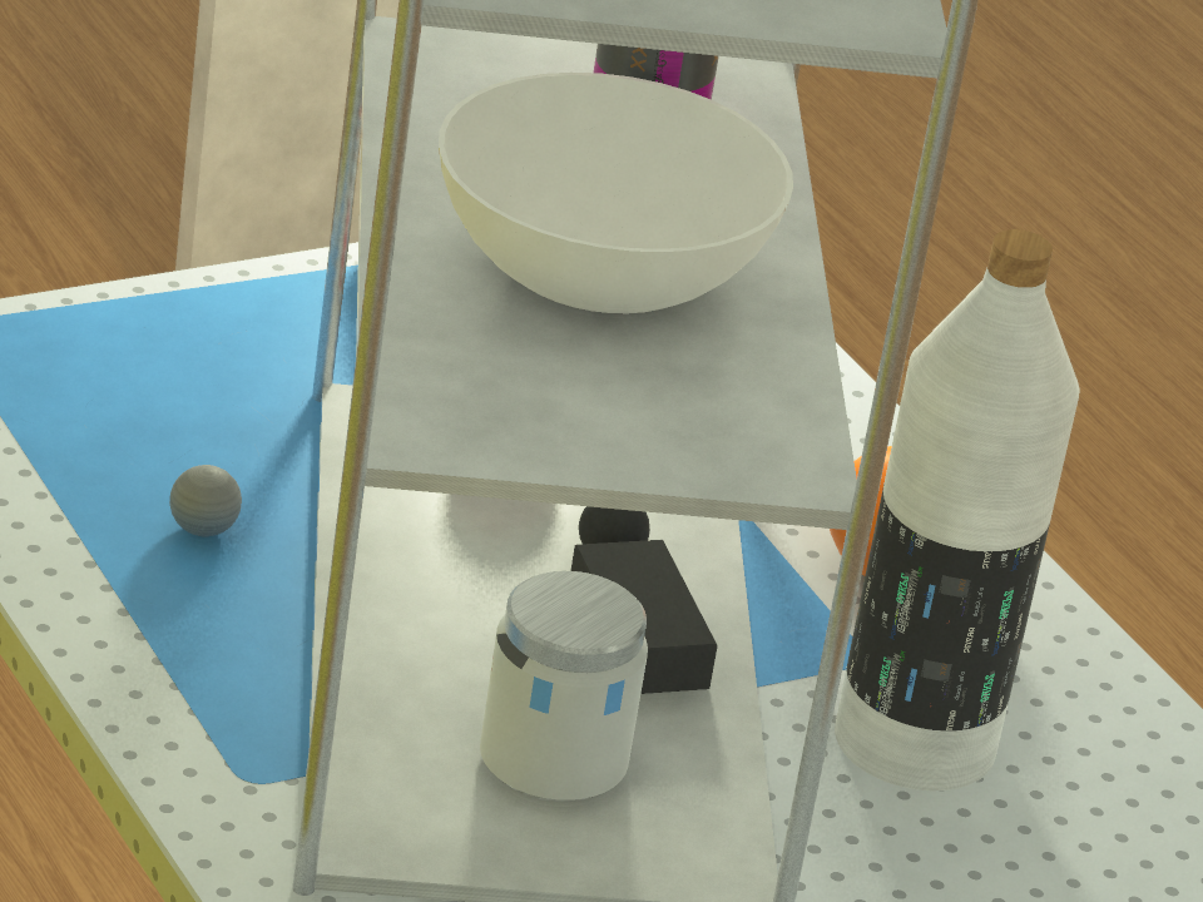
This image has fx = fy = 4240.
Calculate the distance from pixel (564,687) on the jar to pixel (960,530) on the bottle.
0.7 ft
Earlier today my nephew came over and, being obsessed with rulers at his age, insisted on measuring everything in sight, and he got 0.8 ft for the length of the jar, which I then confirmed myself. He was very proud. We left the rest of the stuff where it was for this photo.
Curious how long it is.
0.8 ft
